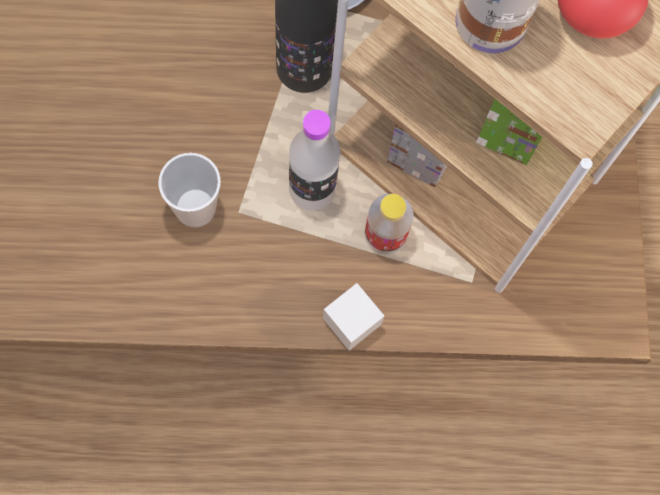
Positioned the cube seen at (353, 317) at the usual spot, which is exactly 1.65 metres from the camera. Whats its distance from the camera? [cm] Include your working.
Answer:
Distance ≈ 165.0 cm, as given
No estimate is needed, so the answer is 165.0 cm.
